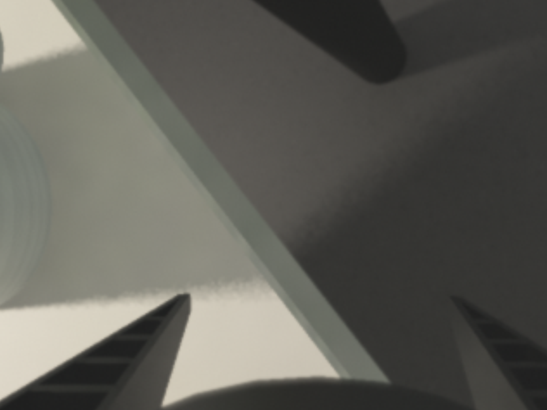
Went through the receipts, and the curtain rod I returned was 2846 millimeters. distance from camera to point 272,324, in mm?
186
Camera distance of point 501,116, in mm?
929
